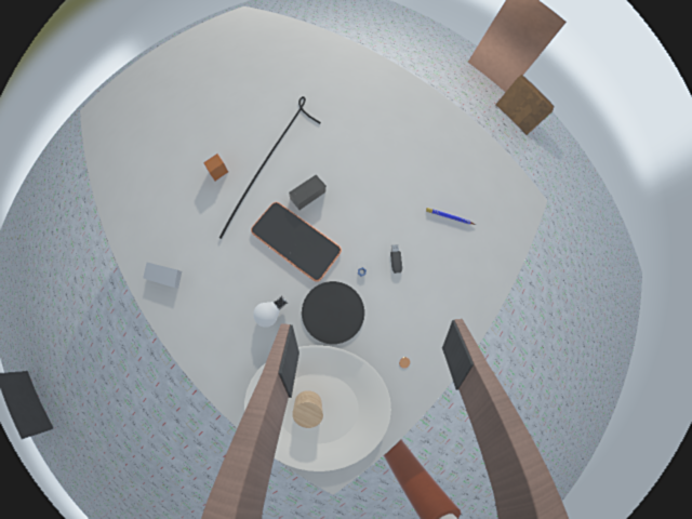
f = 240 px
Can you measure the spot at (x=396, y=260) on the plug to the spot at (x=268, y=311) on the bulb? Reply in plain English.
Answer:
It's about 8.6 inches.
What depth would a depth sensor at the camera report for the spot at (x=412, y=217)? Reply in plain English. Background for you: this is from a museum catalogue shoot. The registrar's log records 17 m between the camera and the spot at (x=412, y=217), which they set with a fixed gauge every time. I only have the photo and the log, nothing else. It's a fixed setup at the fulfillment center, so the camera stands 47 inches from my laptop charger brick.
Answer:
It looks closer to 16.6 inches, so I'd double-check that 17 m.
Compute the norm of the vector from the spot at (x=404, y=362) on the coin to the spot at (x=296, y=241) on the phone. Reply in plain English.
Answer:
approx 10.5 inches
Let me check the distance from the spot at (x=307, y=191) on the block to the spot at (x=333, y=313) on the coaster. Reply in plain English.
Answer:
About 7.9 inches apart.
